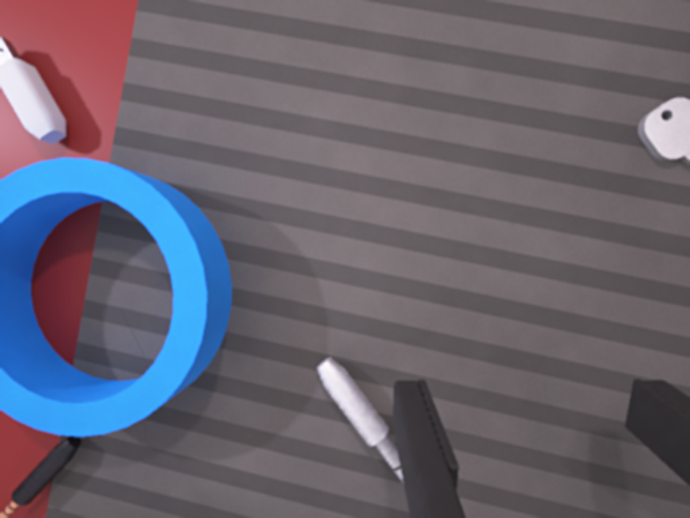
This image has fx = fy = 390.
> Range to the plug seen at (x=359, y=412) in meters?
About 0.147 m
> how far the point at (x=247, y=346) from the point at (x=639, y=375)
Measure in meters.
About 0.153 m
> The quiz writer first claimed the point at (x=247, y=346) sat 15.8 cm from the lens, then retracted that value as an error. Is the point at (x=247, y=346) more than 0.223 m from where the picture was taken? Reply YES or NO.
NO
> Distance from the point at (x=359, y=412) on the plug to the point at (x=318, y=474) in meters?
About 0.036 m
